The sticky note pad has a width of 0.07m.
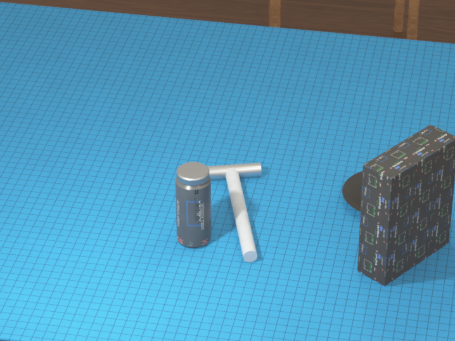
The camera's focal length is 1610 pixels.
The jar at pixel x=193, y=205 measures 0.06m across.
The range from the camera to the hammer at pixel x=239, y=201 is 2.92m.
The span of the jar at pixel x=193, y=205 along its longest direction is 0.15m.
